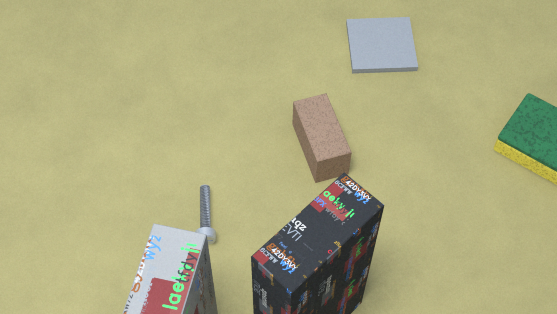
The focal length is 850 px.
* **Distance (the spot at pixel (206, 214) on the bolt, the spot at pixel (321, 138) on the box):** 5 inches.
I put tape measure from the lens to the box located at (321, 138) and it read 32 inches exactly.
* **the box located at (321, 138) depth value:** 32 inches.
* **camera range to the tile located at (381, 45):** 36 inches.
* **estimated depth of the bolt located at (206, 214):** 31 inches.
